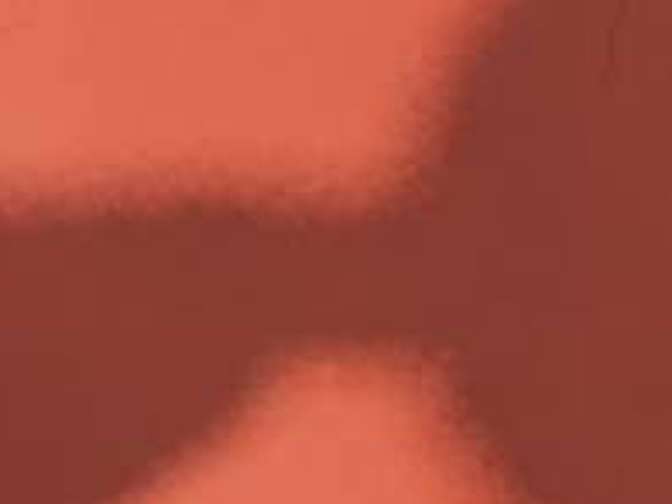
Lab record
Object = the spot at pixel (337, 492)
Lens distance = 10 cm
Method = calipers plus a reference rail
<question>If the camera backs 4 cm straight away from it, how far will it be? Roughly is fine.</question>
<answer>14 cm</answer>
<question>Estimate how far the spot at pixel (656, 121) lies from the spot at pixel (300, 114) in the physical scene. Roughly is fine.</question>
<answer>3 cm</answer>
